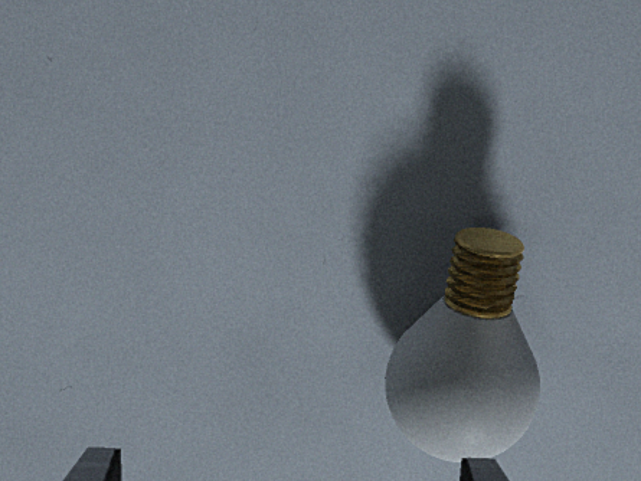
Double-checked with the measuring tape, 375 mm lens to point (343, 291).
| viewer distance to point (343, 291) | 375 mm |
